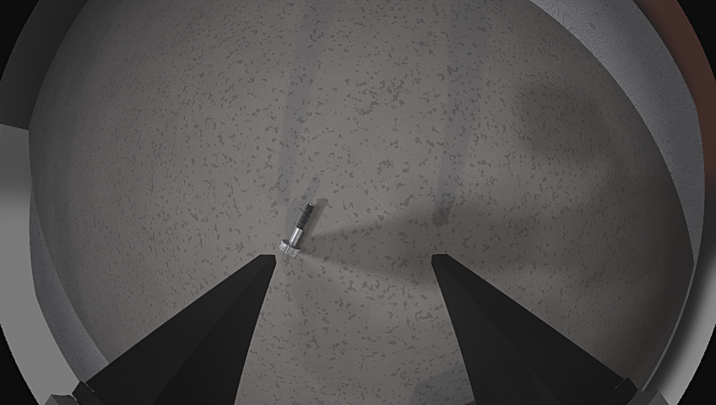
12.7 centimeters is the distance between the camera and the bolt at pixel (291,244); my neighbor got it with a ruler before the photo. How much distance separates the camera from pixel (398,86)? 13.5 centimeters
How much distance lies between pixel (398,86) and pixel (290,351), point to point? 19 centimeters
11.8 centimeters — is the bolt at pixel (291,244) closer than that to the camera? No
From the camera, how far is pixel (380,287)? 13.3 centimeters
